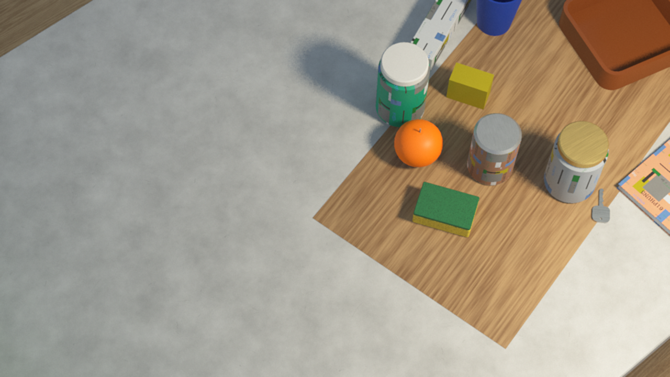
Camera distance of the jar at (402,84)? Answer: 1.92 meters
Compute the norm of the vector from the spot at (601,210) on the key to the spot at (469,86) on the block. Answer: 0.29 meters
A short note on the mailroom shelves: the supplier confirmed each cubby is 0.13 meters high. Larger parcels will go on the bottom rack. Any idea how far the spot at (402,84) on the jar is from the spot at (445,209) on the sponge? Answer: 0.21 meters
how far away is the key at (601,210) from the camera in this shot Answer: 1.97 meters
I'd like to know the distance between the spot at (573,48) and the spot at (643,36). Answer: 0.12 meters
